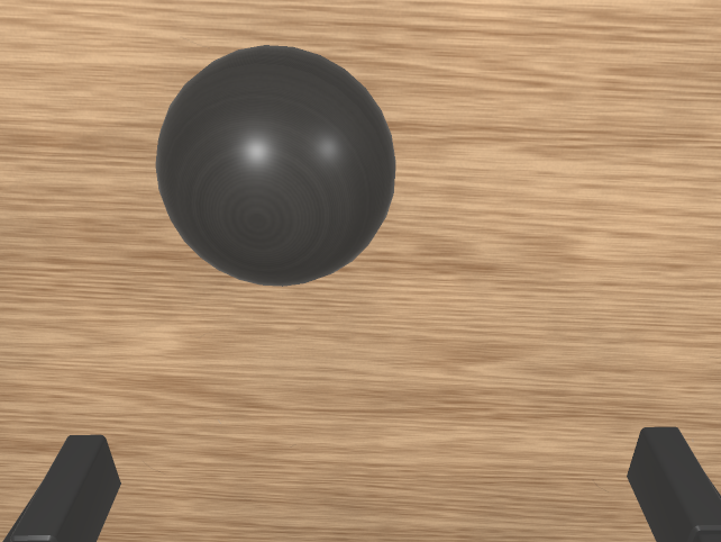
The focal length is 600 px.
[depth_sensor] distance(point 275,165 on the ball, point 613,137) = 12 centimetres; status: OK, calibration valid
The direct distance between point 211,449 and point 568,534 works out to 18 centimetres.
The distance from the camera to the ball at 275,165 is 14 centimetres.
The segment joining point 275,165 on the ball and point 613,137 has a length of 12 centimetres.
